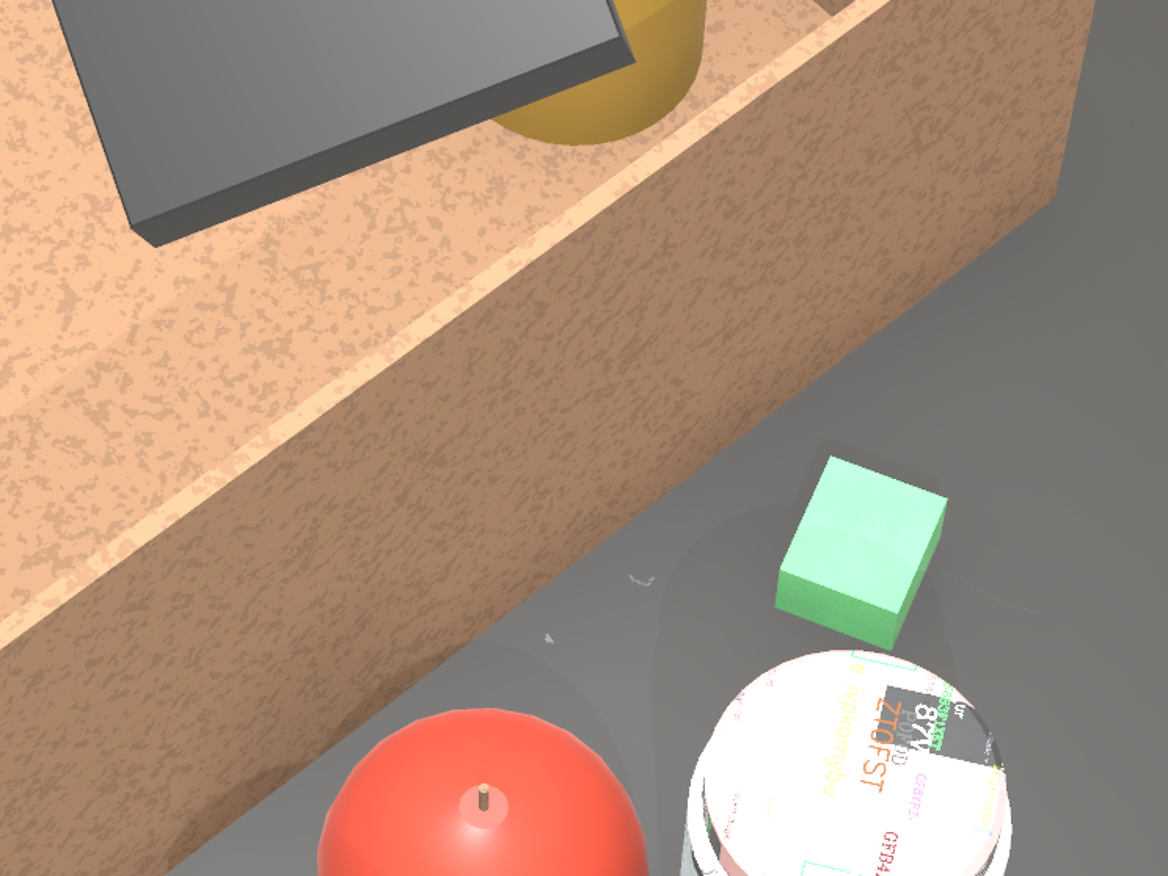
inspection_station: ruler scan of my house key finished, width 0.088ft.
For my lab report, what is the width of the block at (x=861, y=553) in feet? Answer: Roughly 0.1ft.
